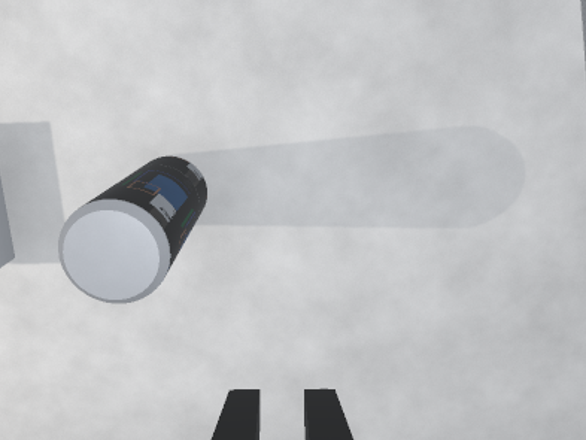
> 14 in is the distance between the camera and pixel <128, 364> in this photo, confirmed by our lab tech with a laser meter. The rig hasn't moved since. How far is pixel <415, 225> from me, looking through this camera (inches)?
around 13 in
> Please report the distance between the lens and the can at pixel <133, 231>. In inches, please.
around 7.9 in
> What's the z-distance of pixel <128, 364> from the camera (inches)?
14 in
